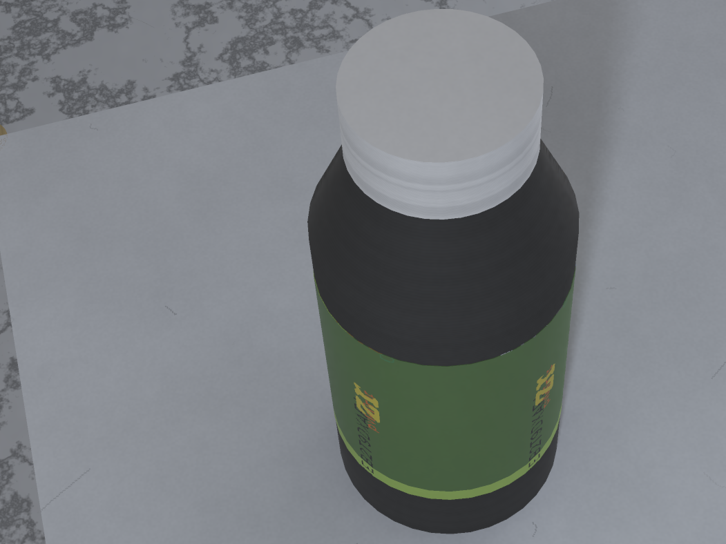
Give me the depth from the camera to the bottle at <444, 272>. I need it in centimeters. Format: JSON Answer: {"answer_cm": 22}
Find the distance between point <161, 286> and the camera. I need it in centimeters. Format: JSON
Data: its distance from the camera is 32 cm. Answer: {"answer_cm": 32}
